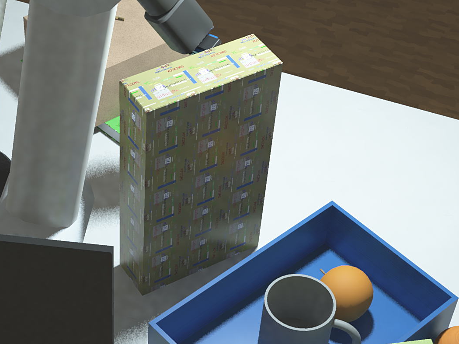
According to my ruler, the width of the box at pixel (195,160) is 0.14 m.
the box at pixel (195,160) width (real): 0.14 m
